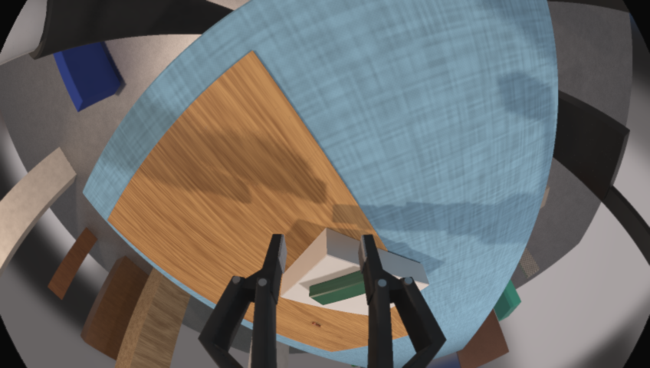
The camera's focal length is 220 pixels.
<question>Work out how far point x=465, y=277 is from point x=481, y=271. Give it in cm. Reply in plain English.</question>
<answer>Just about 3.3 cm.</answer>
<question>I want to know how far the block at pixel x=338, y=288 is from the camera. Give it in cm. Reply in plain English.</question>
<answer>Looks like 17 cm.</answer>
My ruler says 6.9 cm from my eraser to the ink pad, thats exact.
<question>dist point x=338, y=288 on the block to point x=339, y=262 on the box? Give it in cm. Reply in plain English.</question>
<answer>Around 2.6 cm, point to point.</answer>
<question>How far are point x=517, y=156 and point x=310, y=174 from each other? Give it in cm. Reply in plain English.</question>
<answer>Approximately 19.3 cm.</answer>
